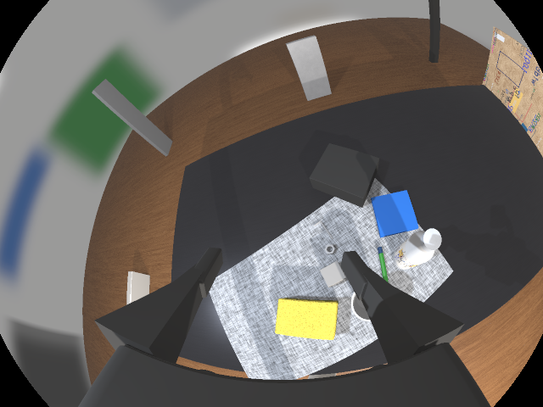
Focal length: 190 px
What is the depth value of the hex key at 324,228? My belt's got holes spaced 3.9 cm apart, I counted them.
39.7 cm
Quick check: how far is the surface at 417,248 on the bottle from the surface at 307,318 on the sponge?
22.2 cm
